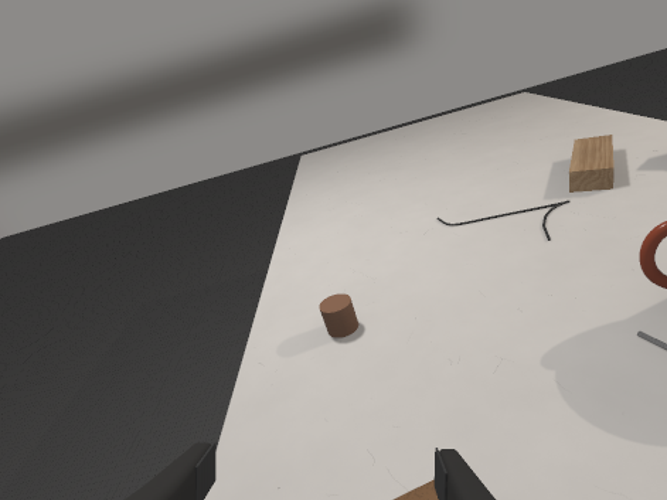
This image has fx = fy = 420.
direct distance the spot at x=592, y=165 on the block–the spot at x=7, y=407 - 209 centimetres
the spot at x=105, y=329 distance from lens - 206 centimetres
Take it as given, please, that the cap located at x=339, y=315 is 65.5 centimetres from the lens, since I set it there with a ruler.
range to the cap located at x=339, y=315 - 65.5 centimetres
